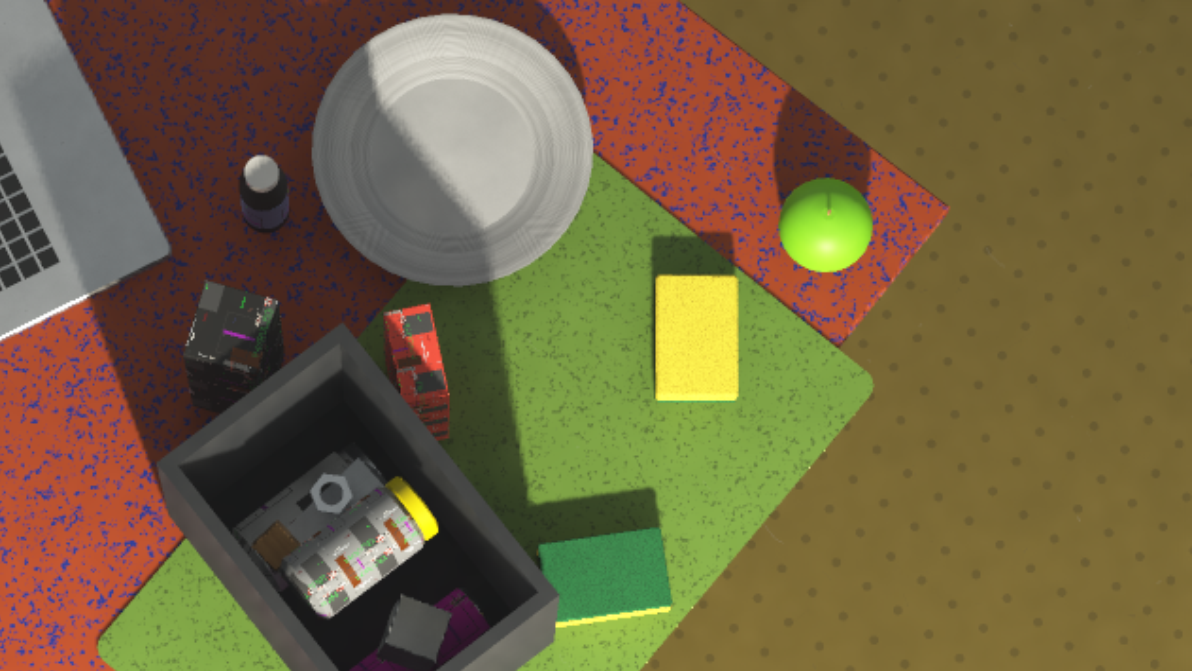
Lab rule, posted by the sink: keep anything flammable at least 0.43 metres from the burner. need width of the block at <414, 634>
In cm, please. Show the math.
Distance ~ 466.3 cm
Opposite edges: (388, 625), (441, 645)
Span in the image = sqrt((441 - 388)**2 + (645 - 625)**2) = 57 px
Focal length ~ 5390 px
True span = distance * span in the image / focal length = 466.3 * 57 / 5390 = 4.9 cm
